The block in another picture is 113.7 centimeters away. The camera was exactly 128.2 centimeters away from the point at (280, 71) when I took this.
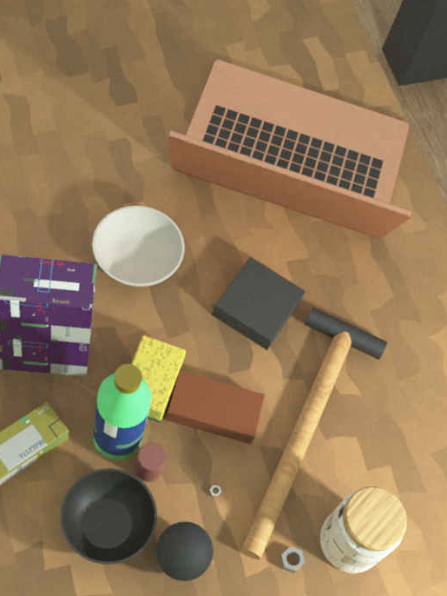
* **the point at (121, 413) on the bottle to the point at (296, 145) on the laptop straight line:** 45.6 centimeters.
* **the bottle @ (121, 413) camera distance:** 91.6 centimeters.
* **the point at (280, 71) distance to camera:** 128.2 centimeters.
